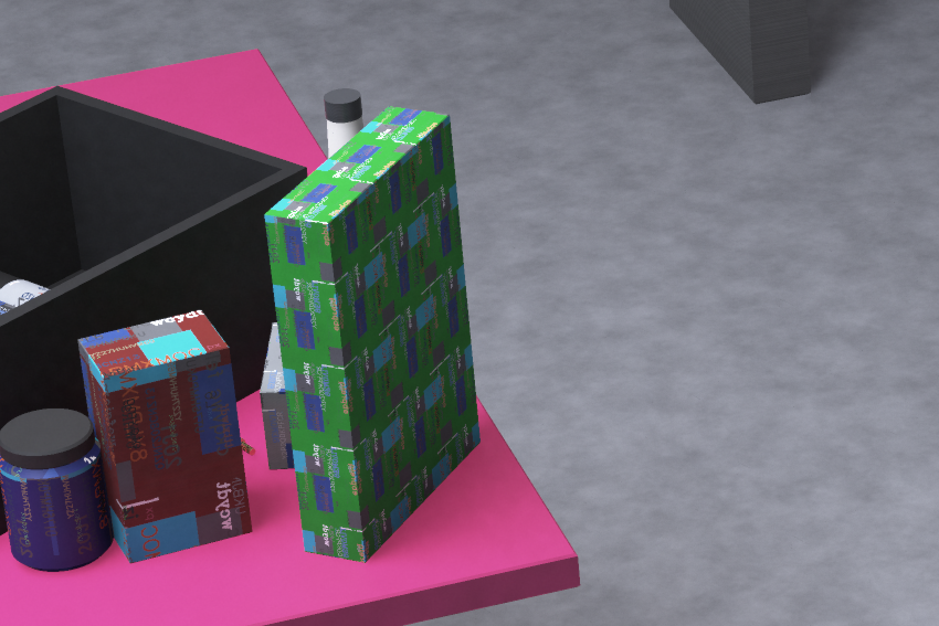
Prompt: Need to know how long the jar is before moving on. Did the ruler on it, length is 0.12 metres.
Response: 0.12 metres.

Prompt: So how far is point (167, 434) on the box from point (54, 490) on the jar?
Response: Straight line: 0.09 metres.

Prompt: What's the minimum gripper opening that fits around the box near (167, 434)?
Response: 0.1 metres

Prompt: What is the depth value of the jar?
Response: That's 3.01 metres.

